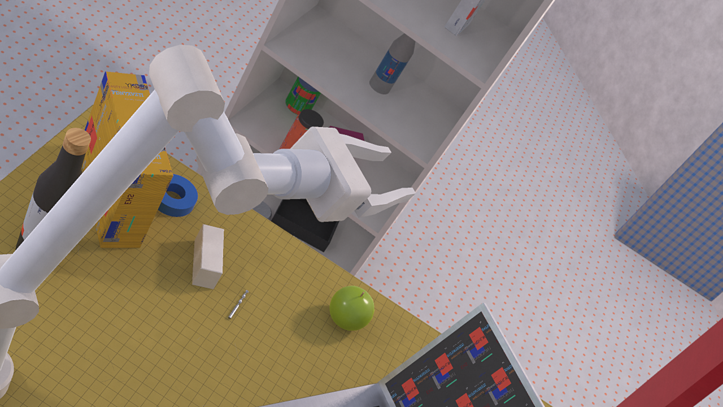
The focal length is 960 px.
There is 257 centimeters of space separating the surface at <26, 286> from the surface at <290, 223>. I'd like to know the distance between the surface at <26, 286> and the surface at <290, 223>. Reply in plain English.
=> Using the given value, 257 centimeters.
